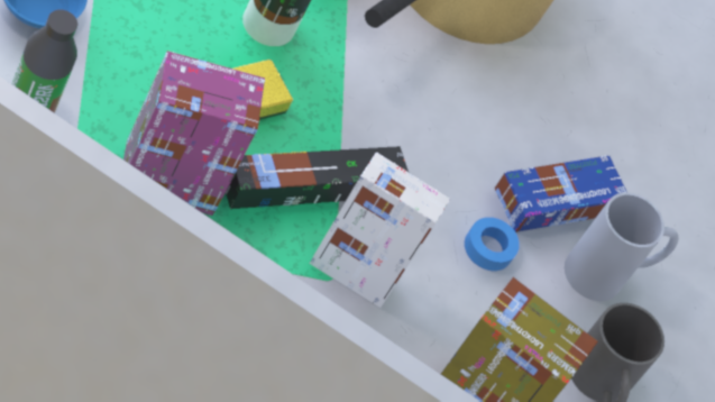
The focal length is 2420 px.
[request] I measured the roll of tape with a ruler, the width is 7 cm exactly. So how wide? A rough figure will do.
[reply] 7 cm
